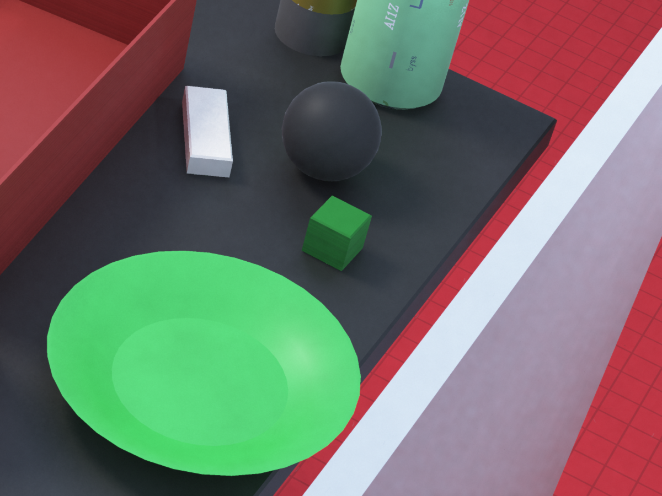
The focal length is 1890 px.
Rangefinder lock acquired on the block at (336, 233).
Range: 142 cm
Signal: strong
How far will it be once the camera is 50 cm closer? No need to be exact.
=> 92 cm
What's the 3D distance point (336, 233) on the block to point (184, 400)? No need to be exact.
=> 20 cm
